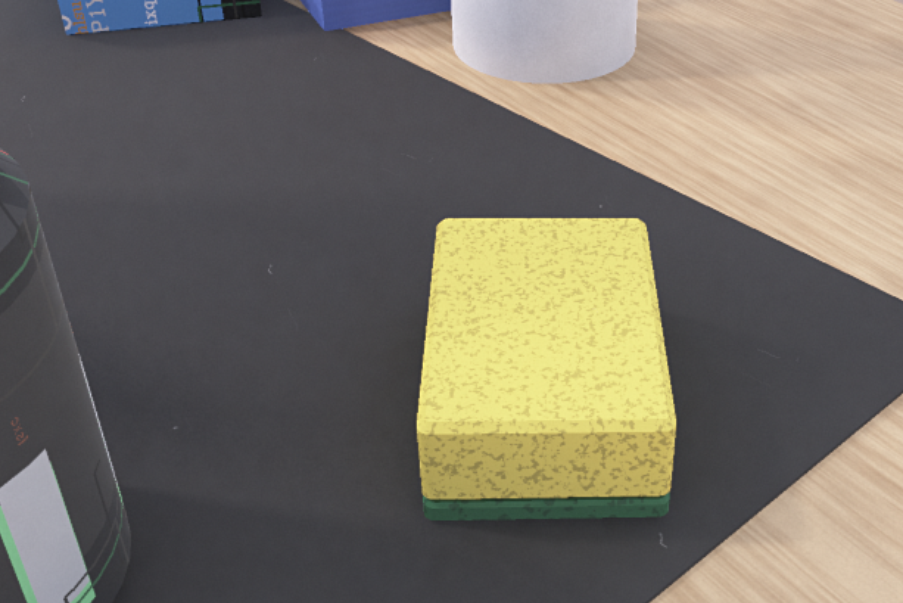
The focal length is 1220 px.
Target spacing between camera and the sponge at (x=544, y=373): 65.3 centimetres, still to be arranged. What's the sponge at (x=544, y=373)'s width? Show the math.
Depth ≈ 28.6 cm
Edges: (423, 369), (668, 369)
Size in the image = 668 - 423 = 245 px
True size = depth × size in the image / focal length = 28.6 × 245 / 1220 = 5.7 cm
